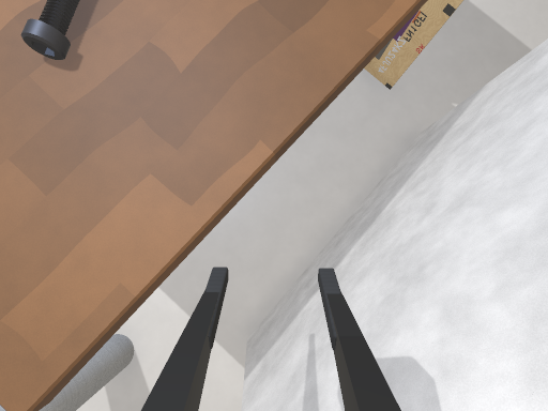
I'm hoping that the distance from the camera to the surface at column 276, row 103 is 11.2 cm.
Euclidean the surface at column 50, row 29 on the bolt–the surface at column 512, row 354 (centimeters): 33.4
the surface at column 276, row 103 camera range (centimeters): 21.5
